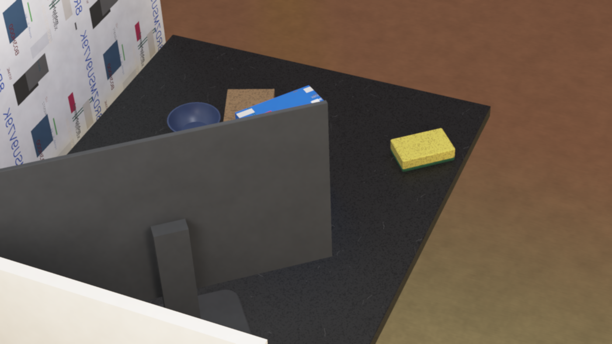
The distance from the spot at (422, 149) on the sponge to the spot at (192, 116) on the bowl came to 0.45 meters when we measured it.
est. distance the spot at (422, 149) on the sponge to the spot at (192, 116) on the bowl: 0.45 meters
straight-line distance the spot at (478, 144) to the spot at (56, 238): 1.67 meters
